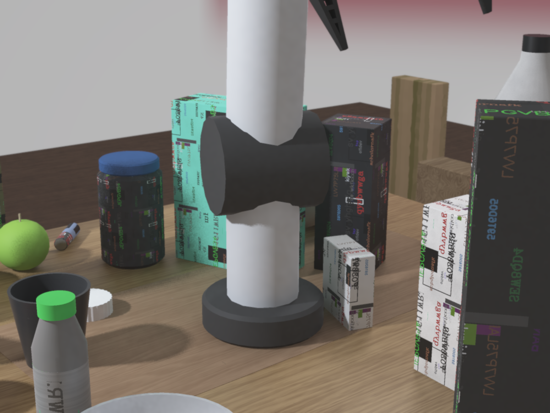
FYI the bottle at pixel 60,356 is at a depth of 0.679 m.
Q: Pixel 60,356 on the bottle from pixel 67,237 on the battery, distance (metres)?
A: 0.518 m
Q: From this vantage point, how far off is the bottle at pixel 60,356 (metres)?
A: 0.679 m
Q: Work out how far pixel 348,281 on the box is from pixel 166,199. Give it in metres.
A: 3.727 m
